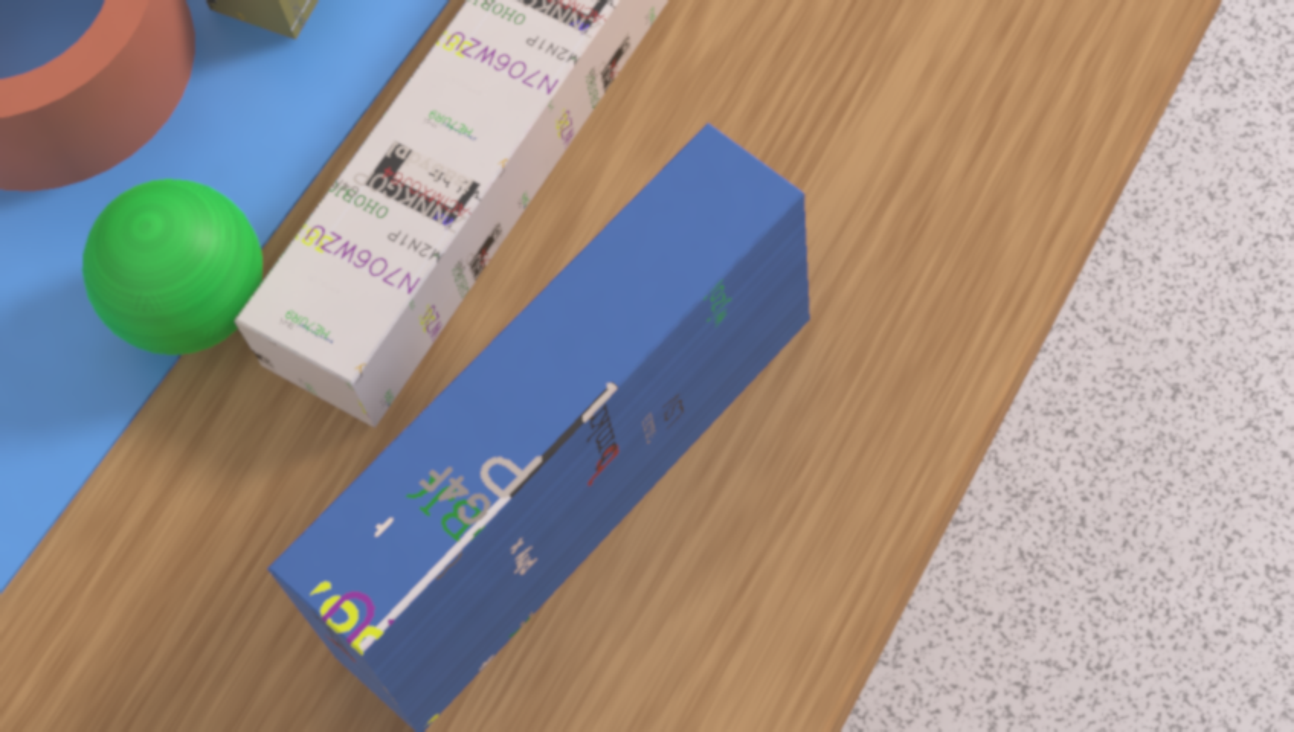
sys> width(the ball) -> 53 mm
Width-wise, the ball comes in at 53 mm.
